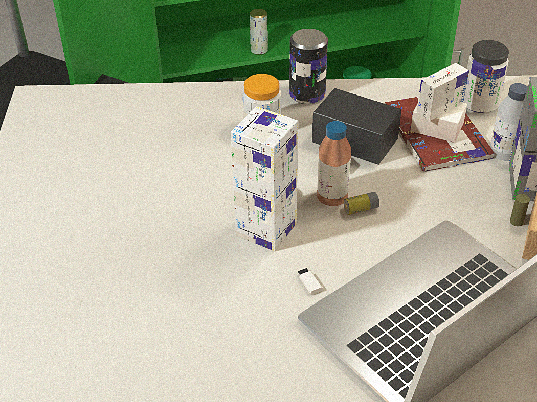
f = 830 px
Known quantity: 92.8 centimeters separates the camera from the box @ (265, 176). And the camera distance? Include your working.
Depth ≈ 92.8 cm (your figure)
Answer: 92.8 cm
